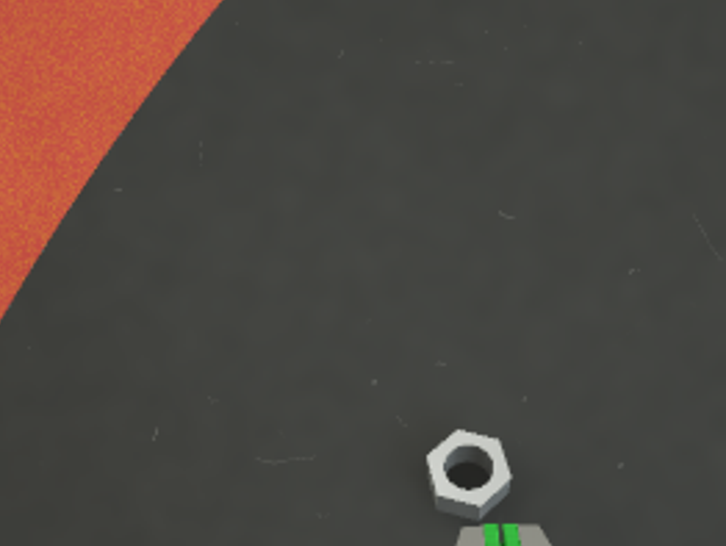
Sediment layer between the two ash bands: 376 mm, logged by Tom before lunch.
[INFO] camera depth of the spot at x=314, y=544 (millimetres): 189
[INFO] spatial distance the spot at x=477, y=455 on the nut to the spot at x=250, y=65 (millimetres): 204
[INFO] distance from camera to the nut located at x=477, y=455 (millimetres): 196
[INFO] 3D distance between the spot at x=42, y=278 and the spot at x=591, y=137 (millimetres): 206
